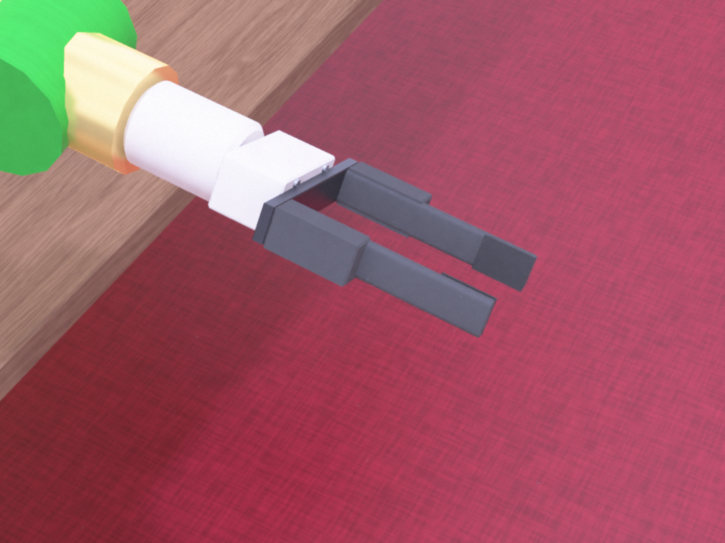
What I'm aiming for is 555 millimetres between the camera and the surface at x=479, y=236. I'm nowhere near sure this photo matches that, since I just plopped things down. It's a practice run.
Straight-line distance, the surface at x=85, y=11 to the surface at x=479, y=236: 228 millimetres.
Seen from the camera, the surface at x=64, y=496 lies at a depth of 1618 millimetres.
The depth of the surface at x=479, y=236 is 628 millimetres.
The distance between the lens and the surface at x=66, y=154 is 1045 millimetres.
